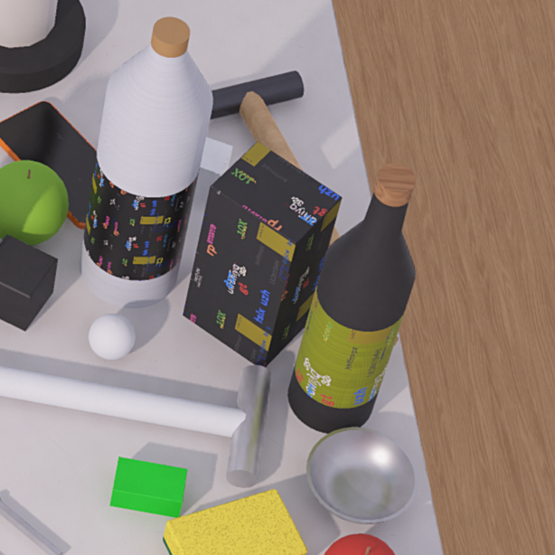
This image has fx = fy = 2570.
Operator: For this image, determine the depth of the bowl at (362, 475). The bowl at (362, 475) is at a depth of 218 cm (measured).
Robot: 218 cm
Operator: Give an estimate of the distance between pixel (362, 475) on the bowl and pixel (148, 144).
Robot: approx. 34 cm
